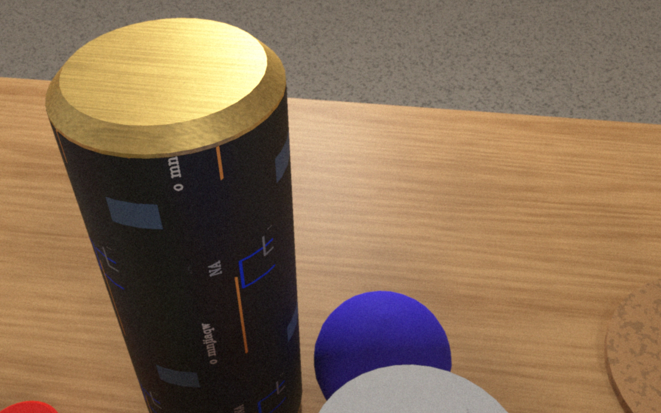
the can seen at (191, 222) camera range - 0.15 meters
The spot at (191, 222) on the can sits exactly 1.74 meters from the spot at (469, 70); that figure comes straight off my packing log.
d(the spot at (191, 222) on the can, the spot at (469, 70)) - 1.74 meters
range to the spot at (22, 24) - 2 meters
